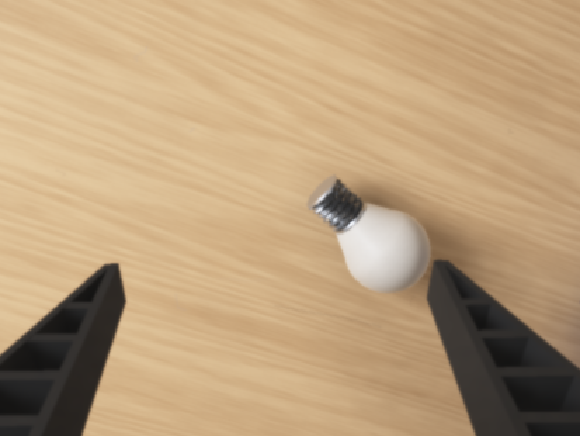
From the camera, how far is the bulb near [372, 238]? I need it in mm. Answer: 165 mm
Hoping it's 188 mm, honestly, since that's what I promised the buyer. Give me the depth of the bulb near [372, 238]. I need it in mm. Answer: 165 mm
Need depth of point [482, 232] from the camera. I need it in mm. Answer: 196 mm
